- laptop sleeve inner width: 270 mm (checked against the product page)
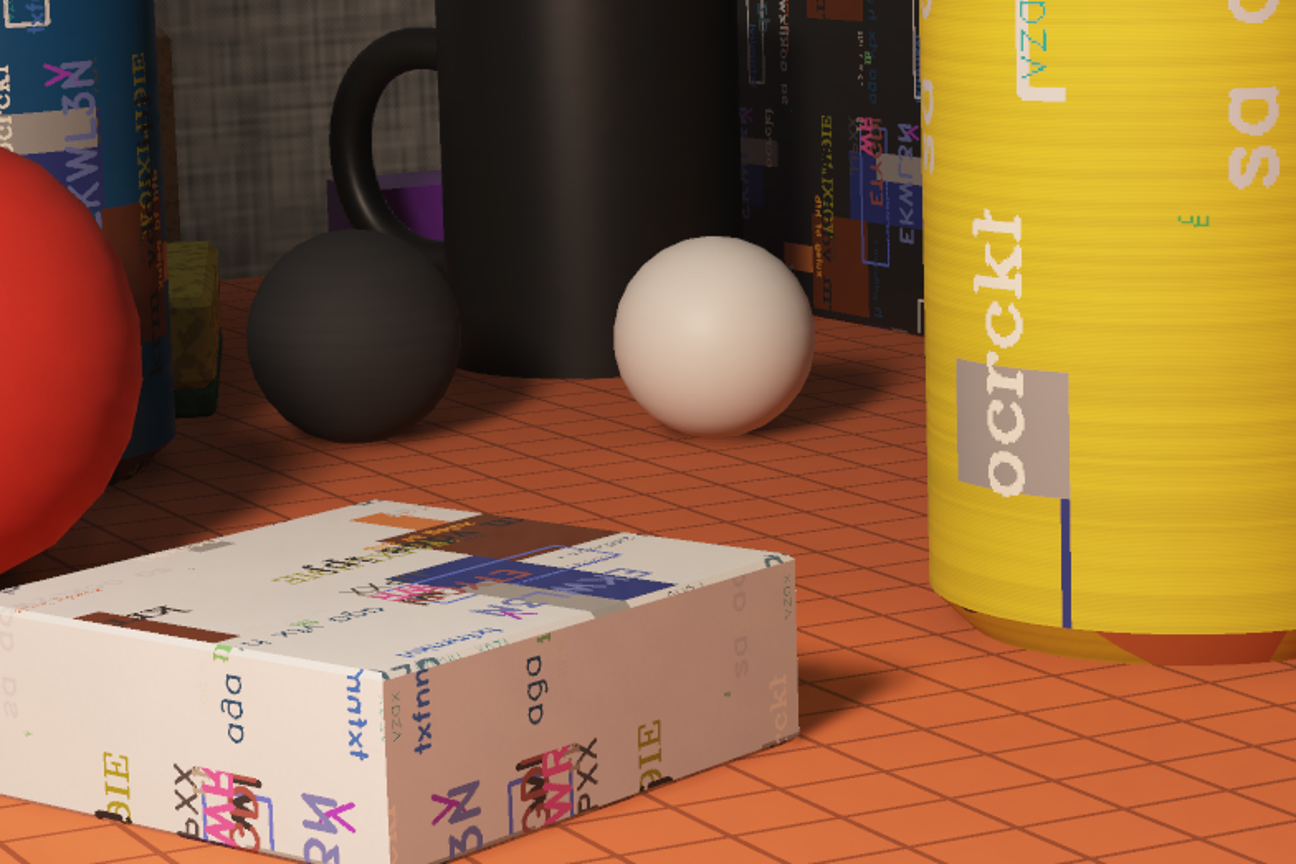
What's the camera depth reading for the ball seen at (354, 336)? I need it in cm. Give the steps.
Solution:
Real span ≈ 4.2 cm
Opposite edges: (247, 337), (460, 337)
Apparent span = 460 − 247 = 213 px
Focal length ≈ 3720 px
Distance = focal length × real span / apparent span = 3720 × 4.2 / 213 = 73.4 cm
